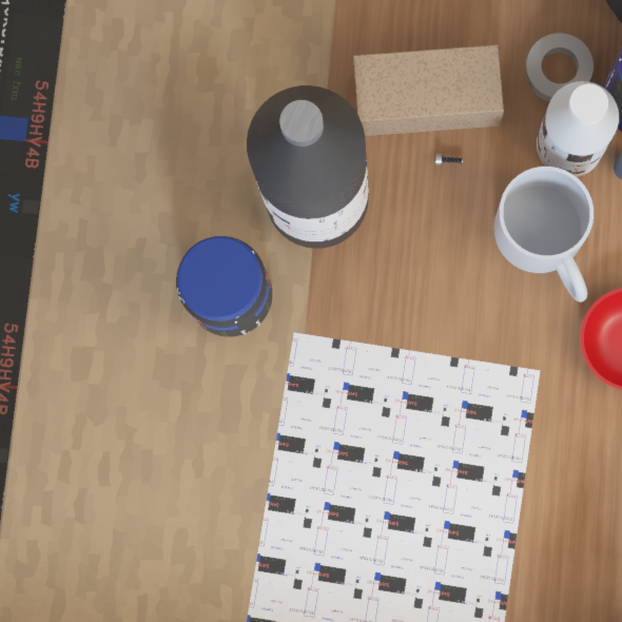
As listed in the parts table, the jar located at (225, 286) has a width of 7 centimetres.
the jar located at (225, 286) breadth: 7 centimetres
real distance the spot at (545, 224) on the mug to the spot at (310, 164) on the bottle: 33 centimetres
